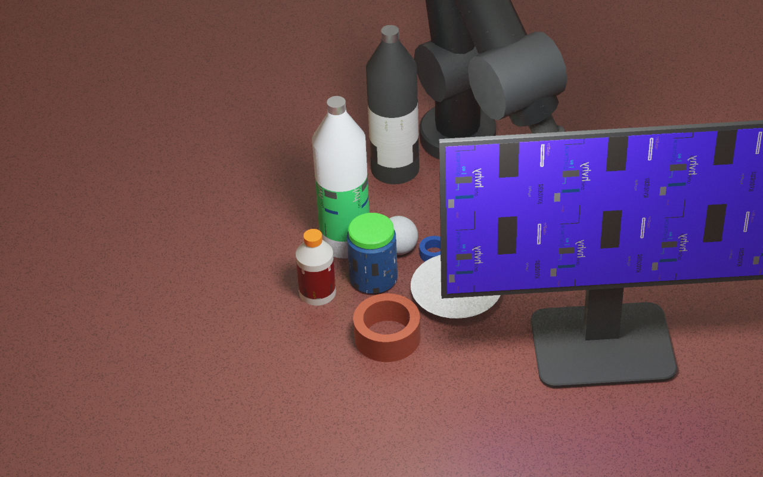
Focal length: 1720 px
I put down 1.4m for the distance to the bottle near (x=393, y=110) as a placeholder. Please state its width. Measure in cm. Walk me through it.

Distance from the camera ≈ 298.0 cm
Opposite edges: (368, 105), (417, 104)
Apparent size = √((417 - 368)² + (105 - 104)²) = 49 px
Actual size = distance from the camera · apparent size / focal length = 298.0 · 49 / 1720 = 8.5 cm
